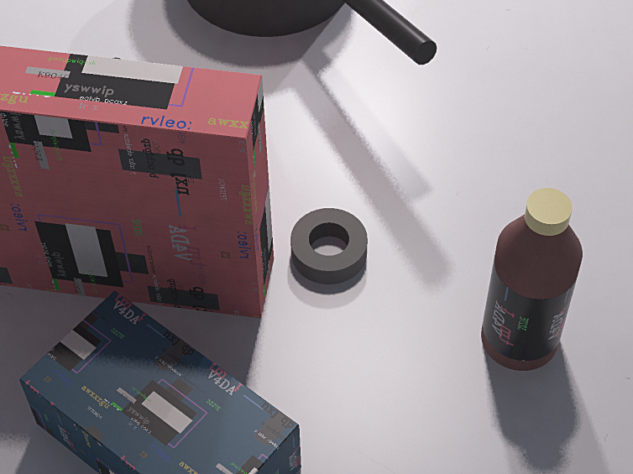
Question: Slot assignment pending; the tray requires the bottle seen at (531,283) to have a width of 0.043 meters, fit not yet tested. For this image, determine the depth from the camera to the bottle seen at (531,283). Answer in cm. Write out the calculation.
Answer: Physical size ≈ 5.7 cm
Opposite edges: (492, 270), (573, 287)
Size in the image = √((573 - 492)² + (287 - 270)²) = 83 px
Focal length ≈ 1280 px
Depth = focal length × physical size / size in the image = 1280 × 5.7 / 83 = 87.9 cm
